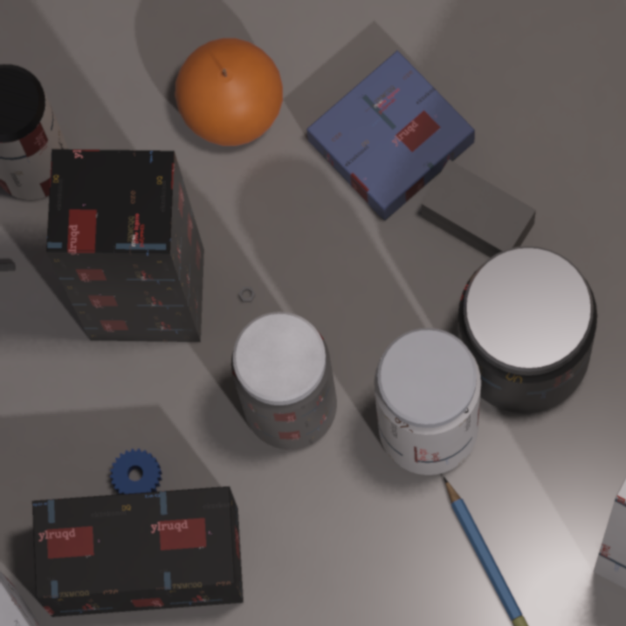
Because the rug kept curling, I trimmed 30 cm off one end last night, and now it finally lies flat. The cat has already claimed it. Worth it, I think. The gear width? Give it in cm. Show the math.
Depth ≈ 187.7 cm
Endpoints: (111, 472), (160, 469)
Size in pixels = √((160 − 111)² + (472 − 469)²) = 49 px
Focal length ≈ 2840 px
Actual size = depth × size in pixels / focal length = 187.7 × 49 / 2840 = 3.2 cm
